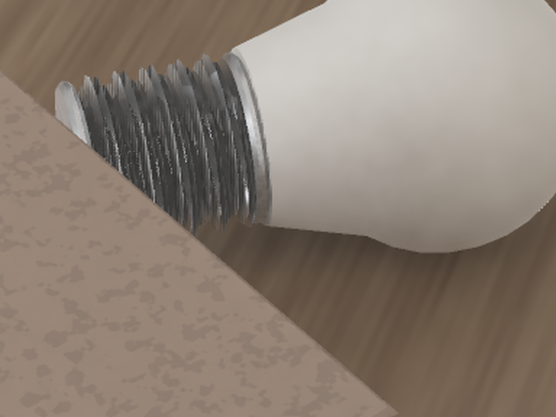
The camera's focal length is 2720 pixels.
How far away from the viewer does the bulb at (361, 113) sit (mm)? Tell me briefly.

It's roughly 376 mm from the lens.

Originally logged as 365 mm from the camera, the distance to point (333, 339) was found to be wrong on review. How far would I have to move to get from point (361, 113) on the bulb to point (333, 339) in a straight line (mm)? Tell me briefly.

About 35 mm apart.

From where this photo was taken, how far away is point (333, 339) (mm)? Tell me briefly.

390 mm or so.

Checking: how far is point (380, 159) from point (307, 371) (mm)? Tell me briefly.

Close to 91 mm.

